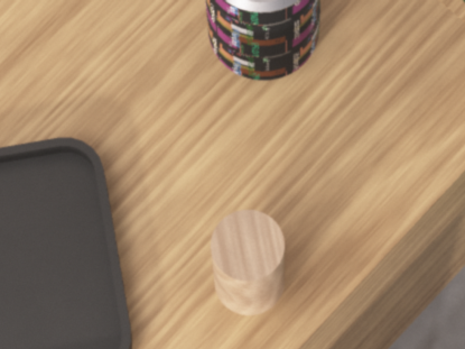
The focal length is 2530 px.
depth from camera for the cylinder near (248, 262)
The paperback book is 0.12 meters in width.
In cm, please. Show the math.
Real span ≈ 3.9 cm
Opposite edges: (213, 262), (284, 262)
Span in the image = 284 - 213 = 71 px
Distance = focal length × real span / span in the image = 2530 × 3.9 / 71 = 139.0 cm
